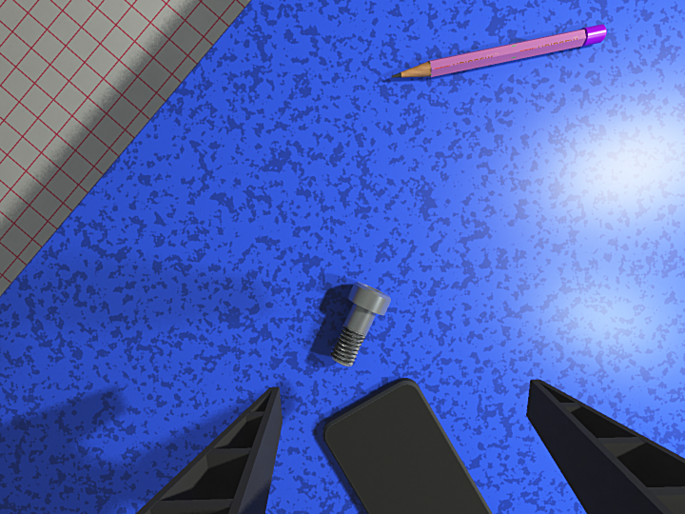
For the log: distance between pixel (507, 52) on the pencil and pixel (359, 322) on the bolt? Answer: 185 mm
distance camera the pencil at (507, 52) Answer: 223 mm
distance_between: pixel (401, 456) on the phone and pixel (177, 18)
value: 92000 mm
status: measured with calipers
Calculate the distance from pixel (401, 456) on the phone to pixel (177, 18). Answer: It looks closer to 976 mm, so I'd double-check that 92000 mm.
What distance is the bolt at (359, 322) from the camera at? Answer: 219 mm
